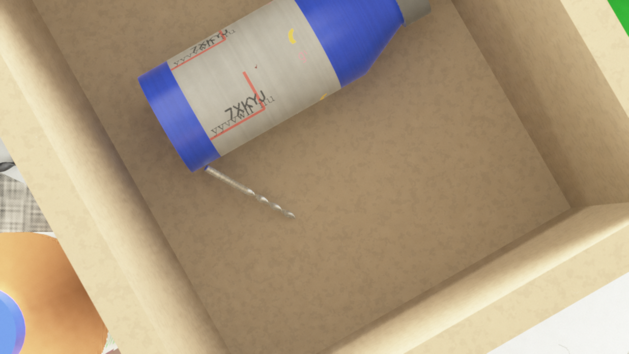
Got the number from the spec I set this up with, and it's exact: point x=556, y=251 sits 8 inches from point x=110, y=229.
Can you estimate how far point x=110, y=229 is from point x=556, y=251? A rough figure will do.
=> Straight line: 8 inches.
